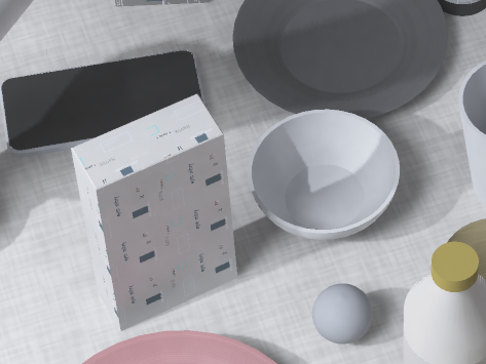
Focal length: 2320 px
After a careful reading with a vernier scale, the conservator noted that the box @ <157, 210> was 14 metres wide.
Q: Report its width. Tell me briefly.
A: About 0.11 metres, going by the photo. Is 14 metres a typo?
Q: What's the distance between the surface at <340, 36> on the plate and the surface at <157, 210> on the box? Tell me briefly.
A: Around 0.3 metres.
